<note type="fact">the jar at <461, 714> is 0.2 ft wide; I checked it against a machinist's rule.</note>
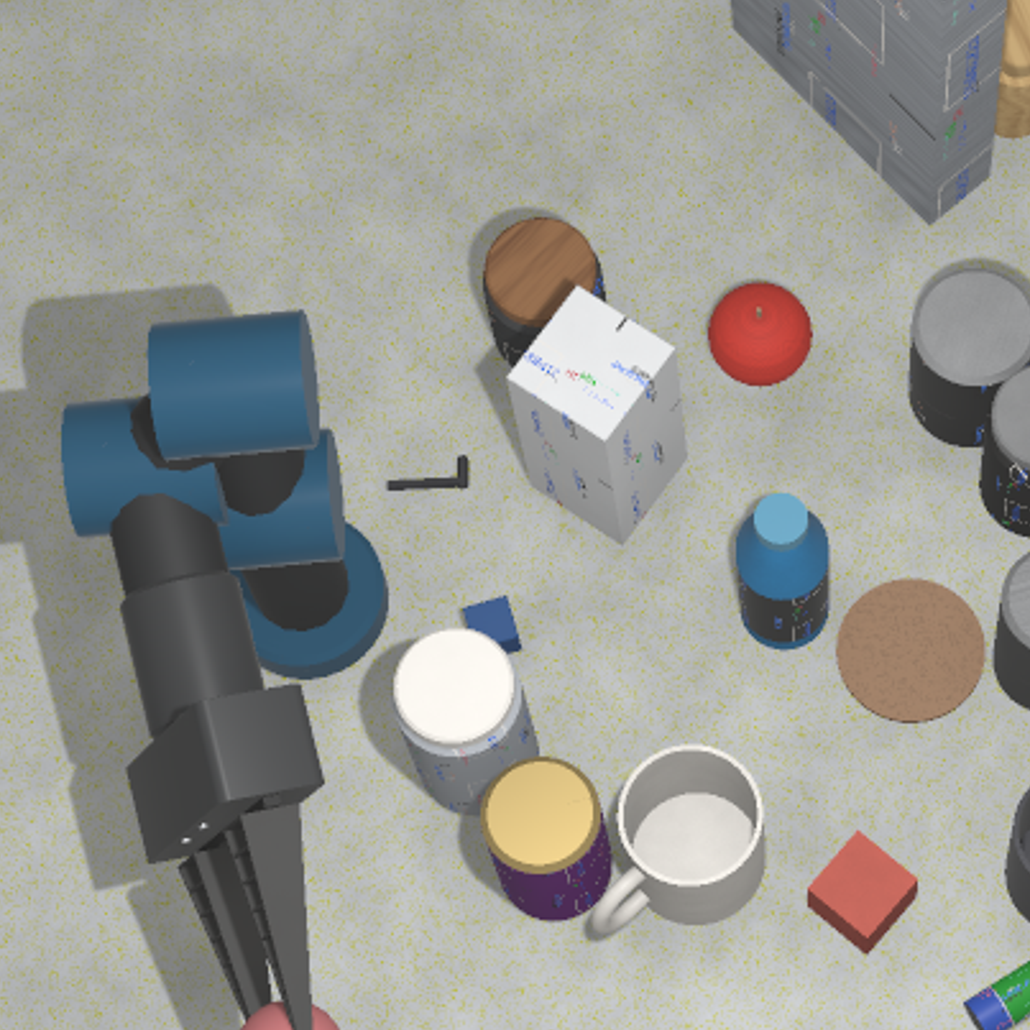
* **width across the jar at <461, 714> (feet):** 0.2
